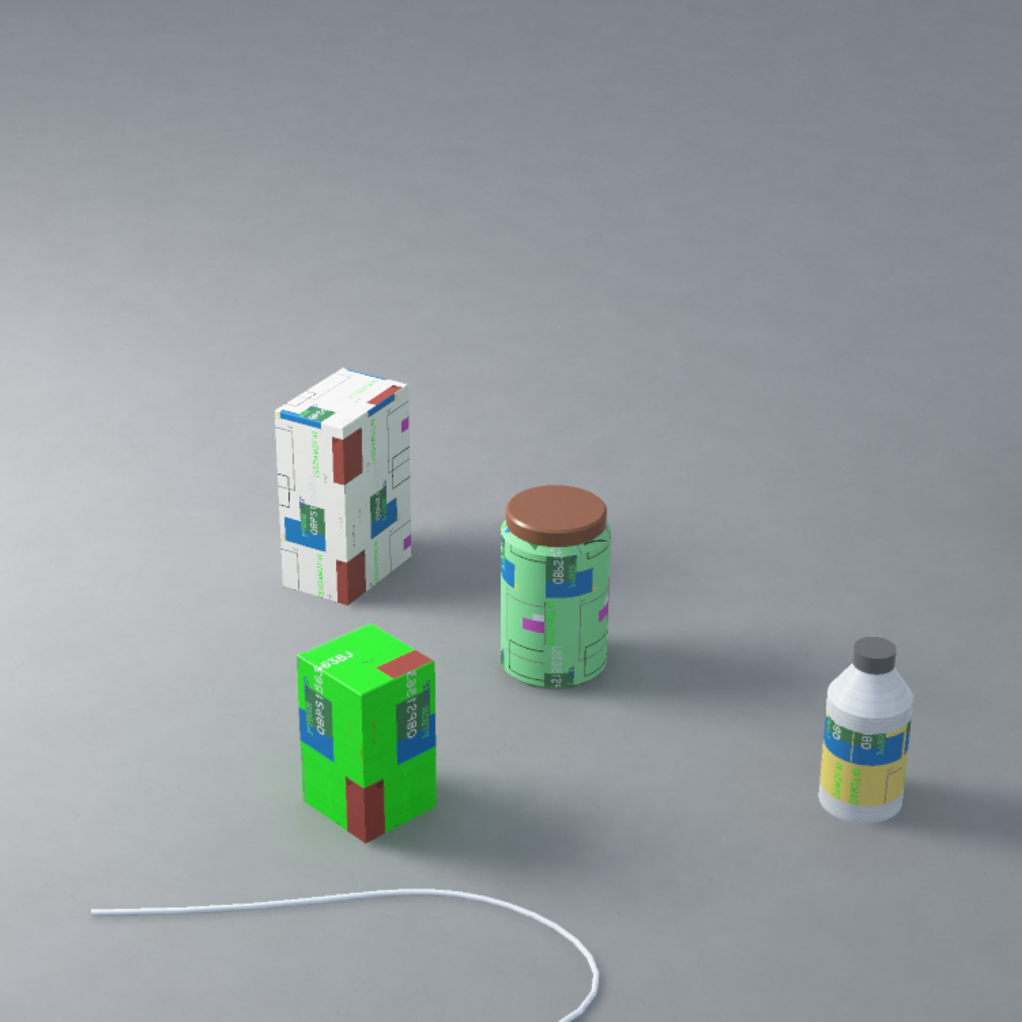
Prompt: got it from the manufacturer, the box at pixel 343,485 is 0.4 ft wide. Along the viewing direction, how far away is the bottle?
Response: Depth: 5.4 ft.

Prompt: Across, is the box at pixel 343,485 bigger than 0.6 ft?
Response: no

